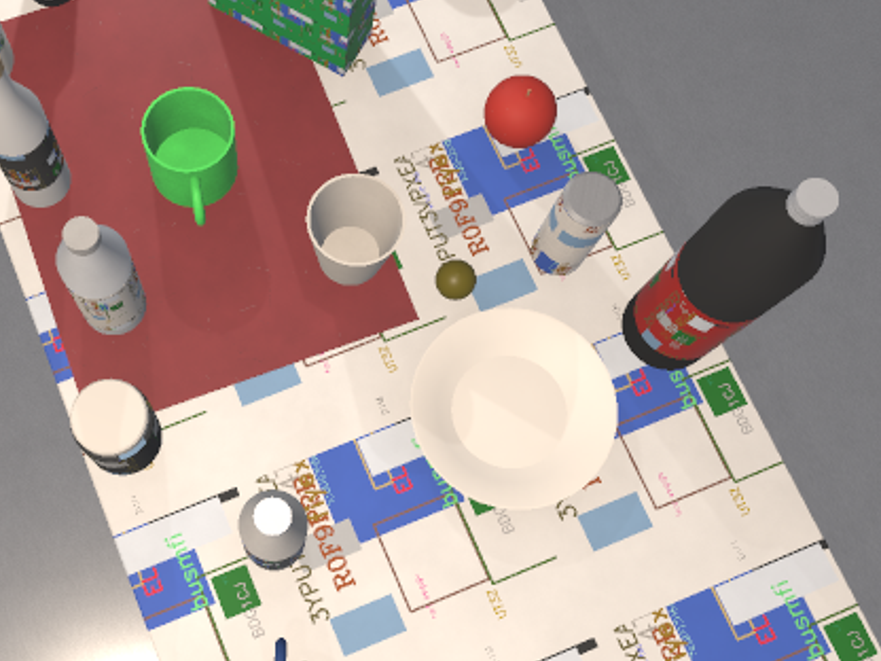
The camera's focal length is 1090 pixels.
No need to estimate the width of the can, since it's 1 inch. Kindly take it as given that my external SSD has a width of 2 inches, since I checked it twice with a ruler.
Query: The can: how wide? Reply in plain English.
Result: 1 inch wide.
